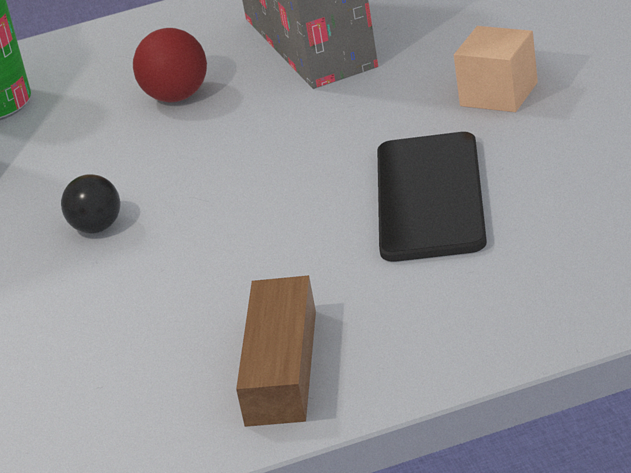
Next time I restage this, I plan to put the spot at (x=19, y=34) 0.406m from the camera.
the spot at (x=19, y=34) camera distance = 3.471m
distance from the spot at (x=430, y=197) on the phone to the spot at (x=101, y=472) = 0.325m
